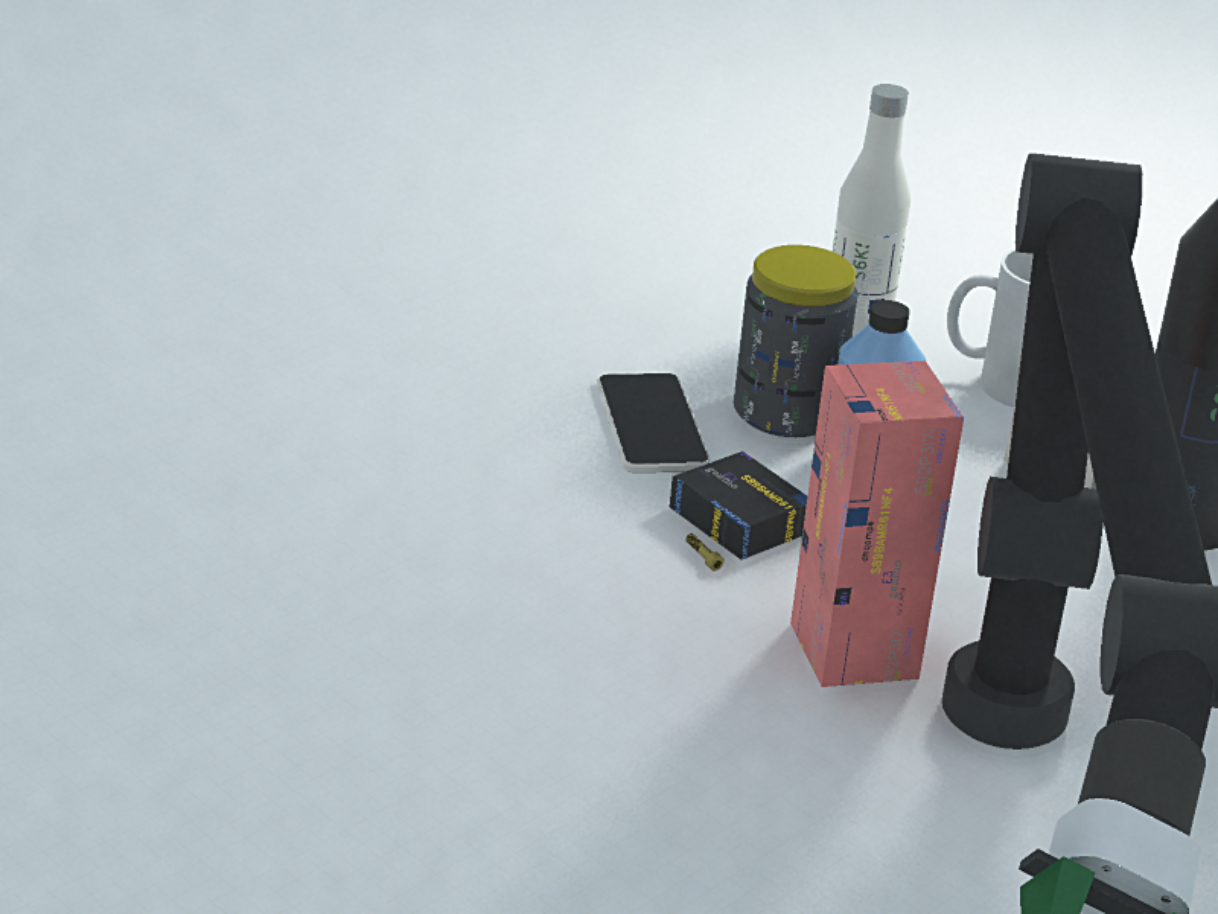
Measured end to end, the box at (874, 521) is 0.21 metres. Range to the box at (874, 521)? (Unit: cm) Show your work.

Actual size = 21.0 cm (your figure)
Endpoints: (855, 683), (898, 363)
Apparent size = sqrt((898 - 855)^2 + (683 - 363)^2) = 323 px
Focal length ≈ 2430 px
Distance from the camera = focal length * actual size / apparent size = 2430 * 21.0 / 323 = 158.0 cm
